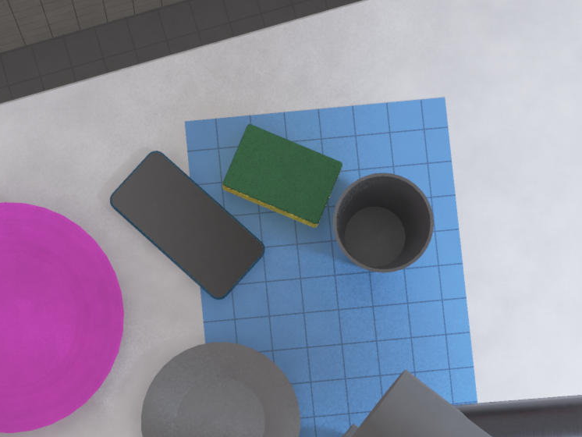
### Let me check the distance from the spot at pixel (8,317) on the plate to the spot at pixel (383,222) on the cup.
About 0.37 meters apart.

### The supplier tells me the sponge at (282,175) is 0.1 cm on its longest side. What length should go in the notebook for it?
I think there's been a mix-up: it looks like 0.1 meters, not 0.1 cm.

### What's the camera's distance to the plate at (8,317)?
Approximately 2.05 meters.

